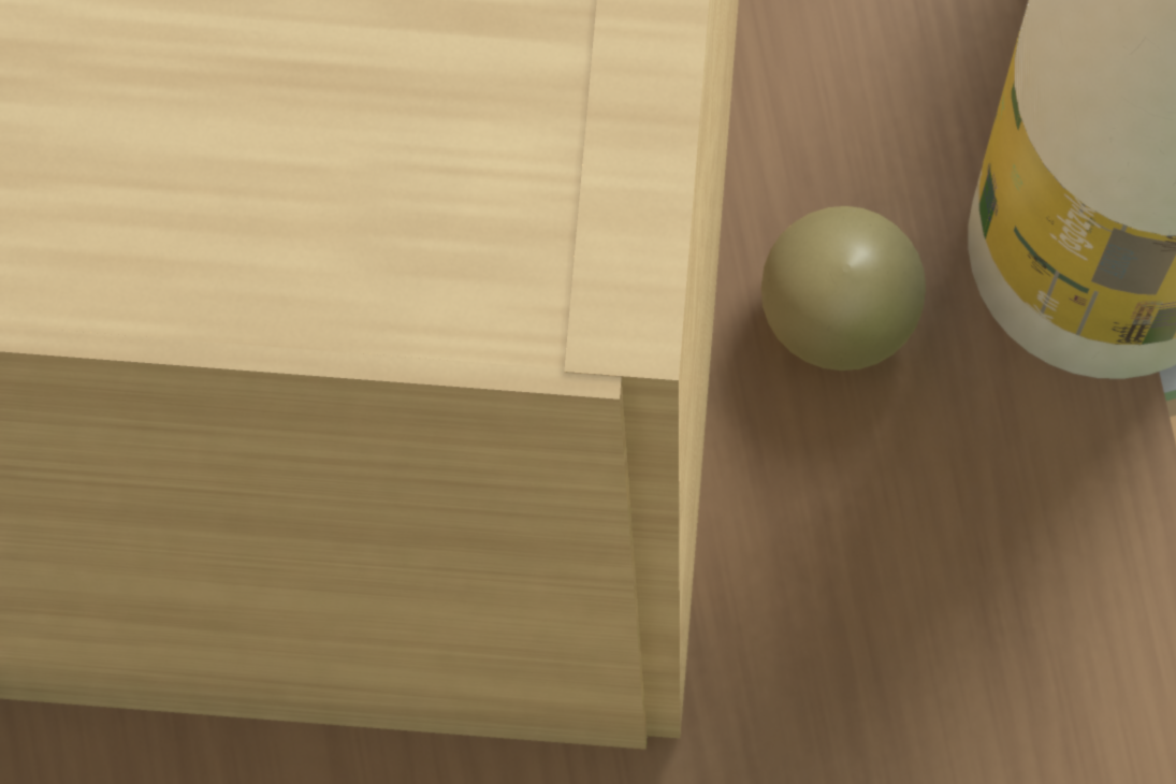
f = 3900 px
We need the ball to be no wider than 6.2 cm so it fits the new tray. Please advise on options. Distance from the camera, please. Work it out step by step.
True size ~ 4.2 cm
Endpoints: (761, 288), (925, 288)
Size in the image = 925 - 761 = 164 px
Distance from the camera = focal length * true size / size in the image = 3900 * 4.2 / 164 = 99.9 cm
